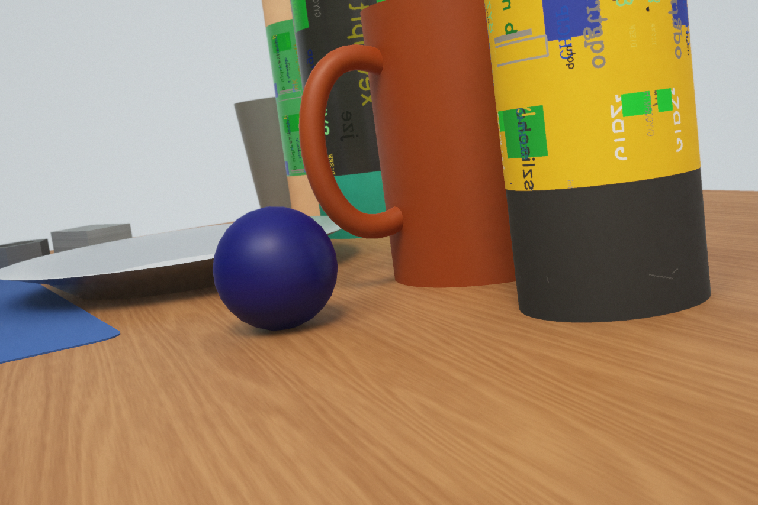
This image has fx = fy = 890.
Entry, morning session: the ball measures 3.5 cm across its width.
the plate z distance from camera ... 44.5 cm.
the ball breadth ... 3.5 cm.
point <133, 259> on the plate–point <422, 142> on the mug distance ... 21.1 cm.
